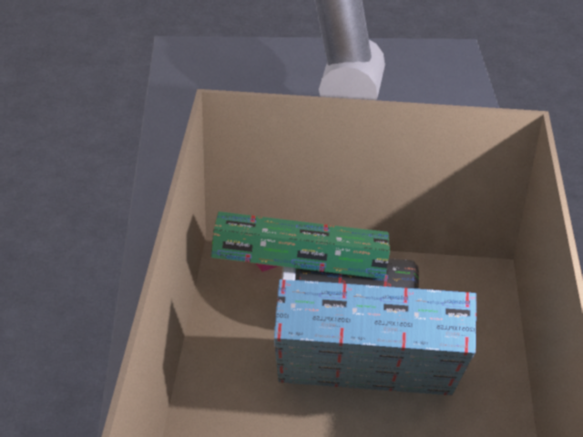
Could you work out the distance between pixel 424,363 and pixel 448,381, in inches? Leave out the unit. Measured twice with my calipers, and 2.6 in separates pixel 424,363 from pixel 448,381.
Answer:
2.6
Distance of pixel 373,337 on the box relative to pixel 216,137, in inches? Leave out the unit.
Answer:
14.2
